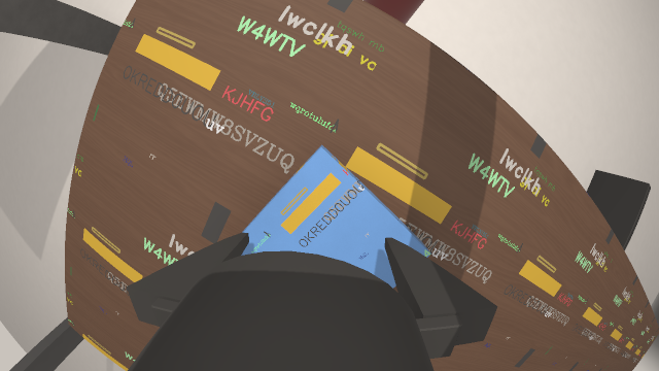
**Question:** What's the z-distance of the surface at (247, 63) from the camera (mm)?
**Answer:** 170 mm

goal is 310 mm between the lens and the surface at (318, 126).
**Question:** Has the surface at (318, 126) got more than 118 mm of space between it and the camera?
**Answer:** yes

